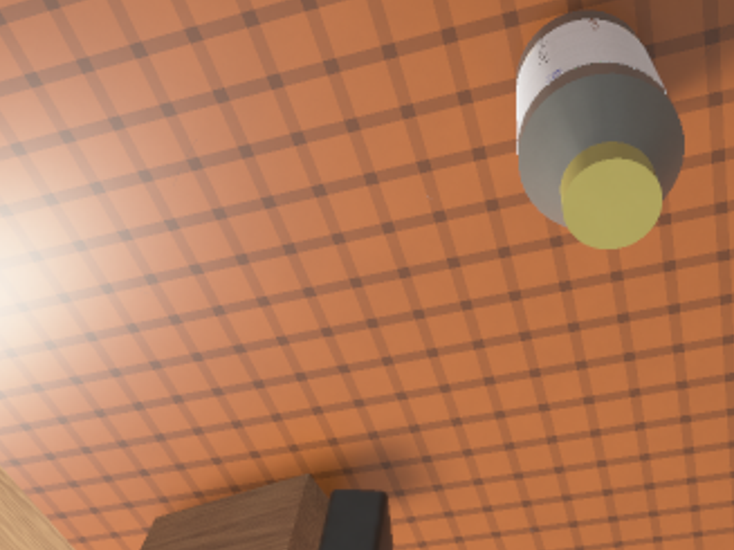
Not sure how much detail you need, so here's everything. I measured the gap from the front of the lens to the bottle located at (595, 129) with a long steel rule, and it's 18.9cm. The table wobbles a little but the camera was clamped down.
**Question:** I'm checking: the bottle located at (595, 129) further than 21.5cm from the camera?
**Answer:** No.

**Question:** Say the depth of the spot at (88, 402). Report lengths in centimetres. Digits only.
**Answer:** 37.9

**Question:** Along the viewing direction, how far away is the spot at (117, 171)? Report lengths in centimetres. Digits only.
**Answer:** 31.1

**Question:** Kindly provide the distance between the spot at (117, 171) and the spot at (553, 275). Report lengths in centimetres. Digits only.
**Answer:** 17.4

